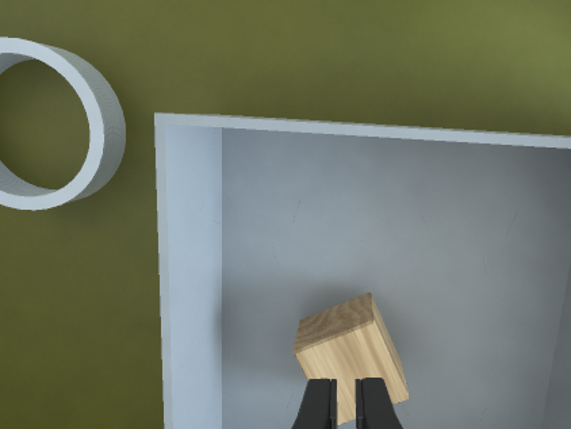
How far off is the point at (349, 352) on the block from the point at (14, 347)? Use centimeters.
22.7 cm
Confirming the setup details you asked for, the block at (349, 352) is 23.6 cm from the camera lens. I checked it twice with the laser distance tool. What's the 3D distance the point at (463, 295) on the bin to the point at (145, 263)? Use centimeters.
20.1 cm
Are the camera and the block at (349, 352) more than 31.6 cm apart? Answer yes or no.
no
